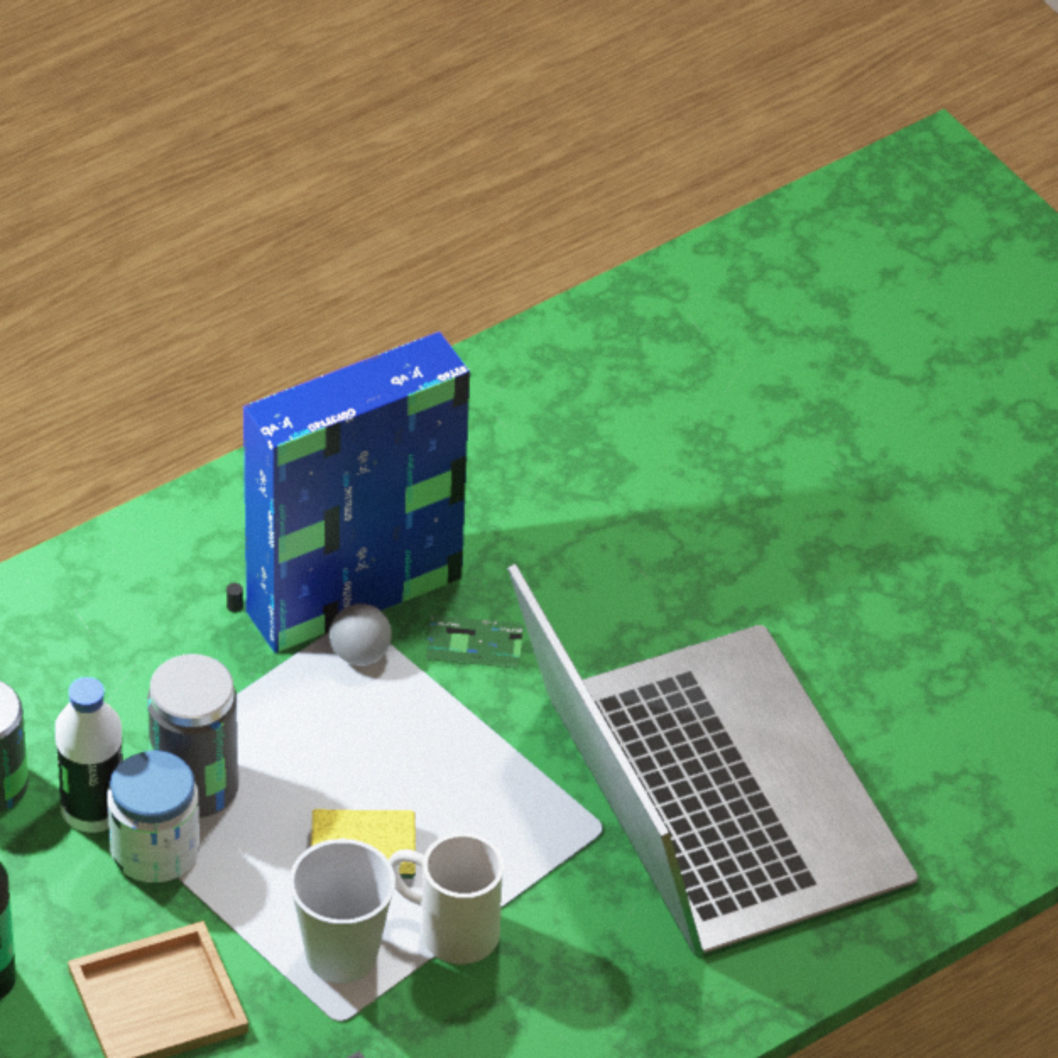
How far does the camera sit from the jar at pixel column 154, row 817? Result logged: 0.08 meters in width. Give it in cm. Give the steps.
Actual size = 8.0 cm (from the question)
Edges: (109, 816), (198, 816)
Size in the image = 198 − 109 = 89 px
Focal length ≈ 4520 px
Depth = focal length × actual size / size in the image = 4520 × 8.0 / 89 = 406.3 cm
